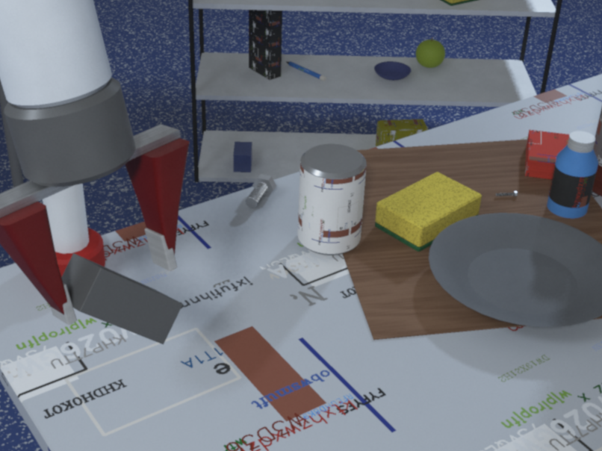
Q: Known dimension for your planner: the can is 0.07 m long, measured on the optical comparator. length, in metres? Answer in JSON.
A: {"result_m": 0.07}
